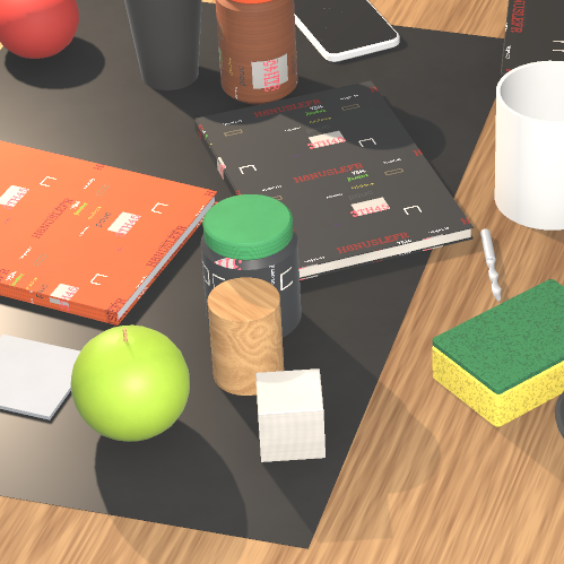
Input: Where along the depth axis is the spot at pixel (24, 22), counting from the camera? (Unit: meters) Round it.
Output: Approximately 2 meters.
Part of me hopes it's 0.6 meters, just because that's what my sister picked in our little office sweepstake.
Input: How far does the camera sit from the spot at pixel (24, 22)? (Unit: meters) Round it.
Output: Around 2 meters.
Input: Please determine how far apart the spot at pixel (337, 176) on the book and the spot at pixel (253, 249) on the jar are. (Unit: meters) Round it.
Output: Just about 0.2 meters.
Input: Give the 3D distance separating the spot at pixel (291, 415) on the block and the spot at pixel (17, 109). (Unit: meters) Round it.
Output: Close to 0.5 meters.
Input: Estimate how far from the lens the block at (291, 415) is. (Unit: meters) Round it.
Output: 1.6 meters or so.
